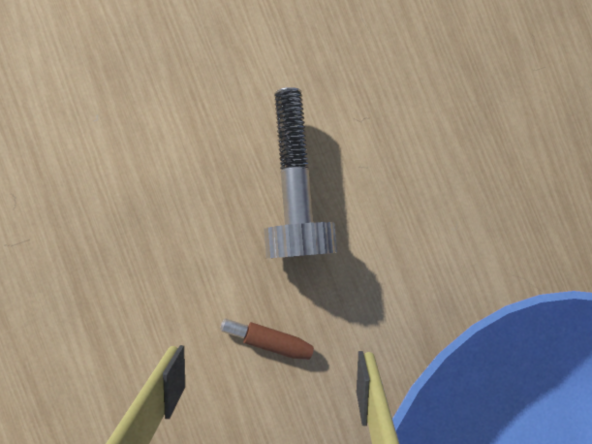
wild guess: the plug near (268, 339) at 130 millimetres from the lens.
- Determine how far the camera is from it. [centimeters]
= 18
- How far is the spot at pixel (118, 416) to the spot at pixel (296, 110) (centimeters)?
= 13.9
